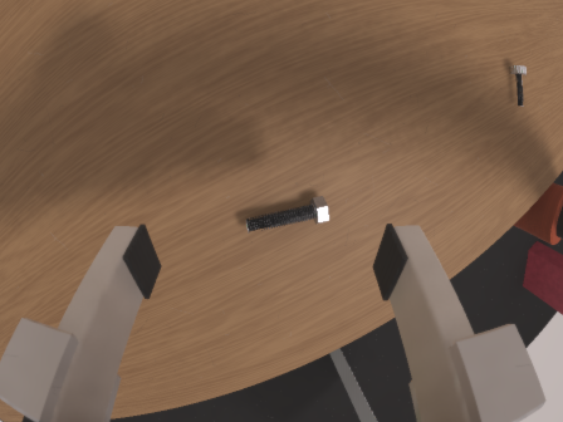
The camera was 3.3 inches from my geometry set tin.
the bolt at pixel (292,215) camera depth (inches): 6
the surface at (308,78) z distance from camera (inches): 6
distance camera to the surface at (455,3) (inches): 6
